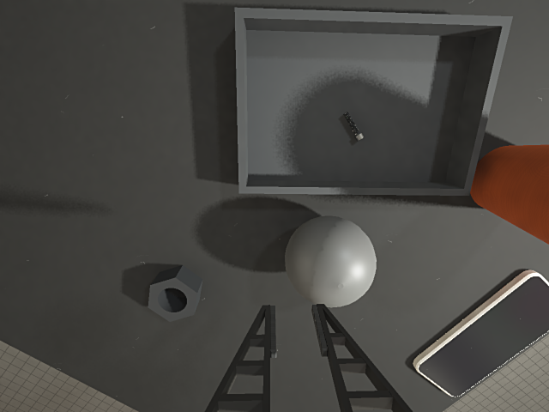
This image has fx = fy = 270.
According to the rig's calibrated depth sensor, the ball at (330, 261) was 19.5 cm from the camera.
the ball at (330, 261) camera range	19.5 cm
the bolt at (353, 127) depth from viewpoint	22.9 cm
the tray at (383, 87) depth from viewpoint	22.5 cm
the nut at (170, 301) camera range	27.4 cm
